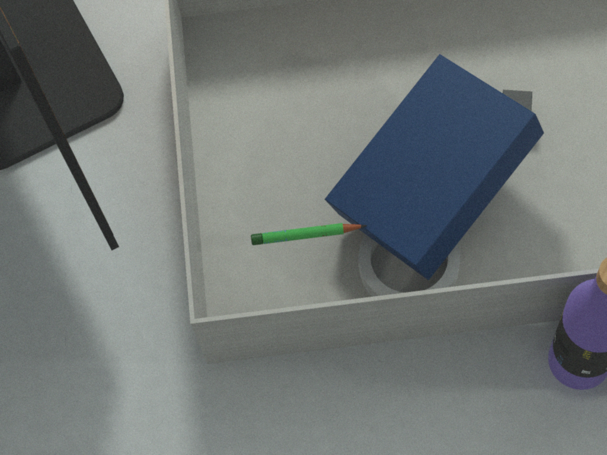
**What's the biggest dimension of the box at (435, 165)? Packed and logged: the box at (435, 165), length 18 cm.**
18 cm, as you mentioned.

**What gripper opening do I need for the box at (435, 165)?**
12 cm

